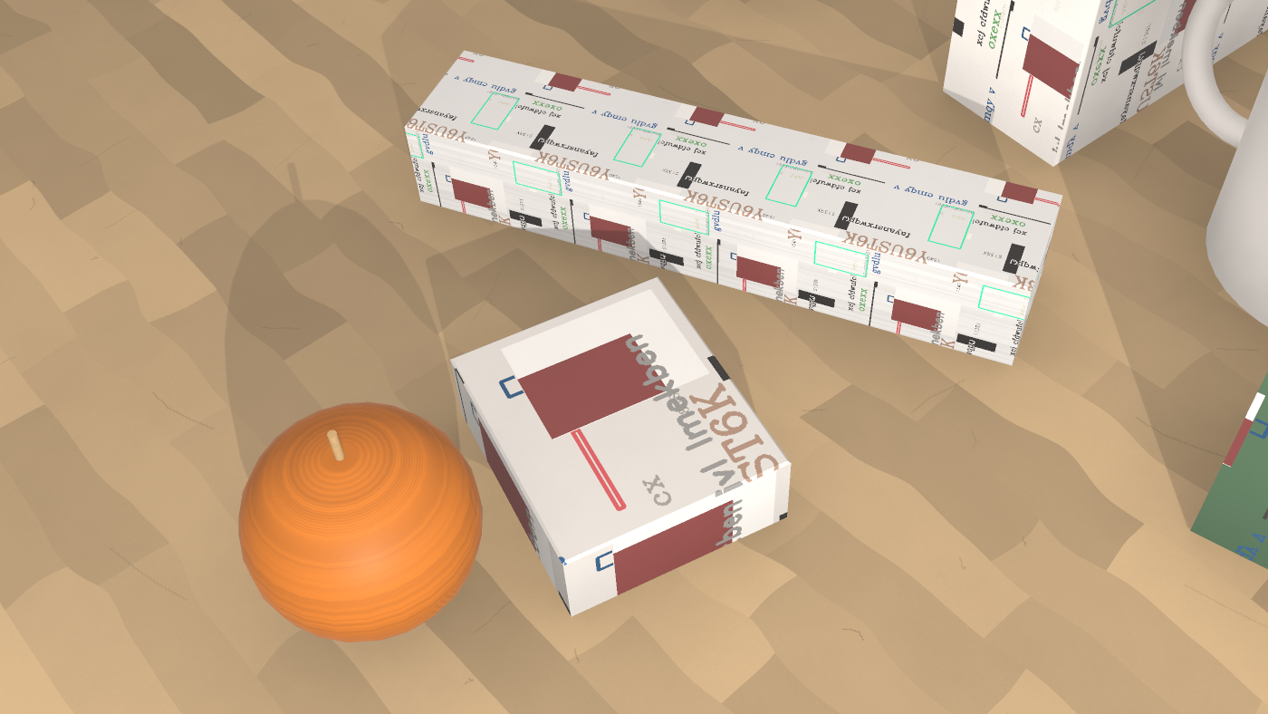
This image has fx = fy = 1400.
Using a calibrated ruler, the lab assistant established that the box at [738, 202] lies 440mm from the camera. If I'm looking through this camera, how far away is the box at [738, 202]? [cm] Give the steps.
Distance from the camera = 44.0 cm, as given
No estimate is needed, so the answer is 44.0 cm.
